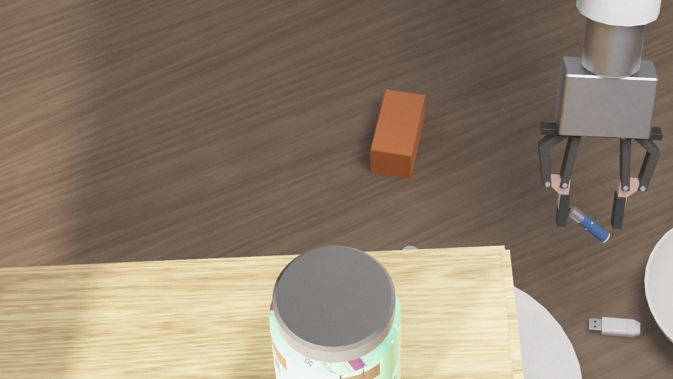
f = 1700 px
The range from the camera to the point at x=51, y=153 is 173.3 cm.
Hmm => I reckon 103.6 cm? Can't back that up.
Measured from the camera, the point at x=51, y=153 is 173.3 cm away.
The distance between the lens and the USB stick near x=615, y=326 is 159.3 cm.
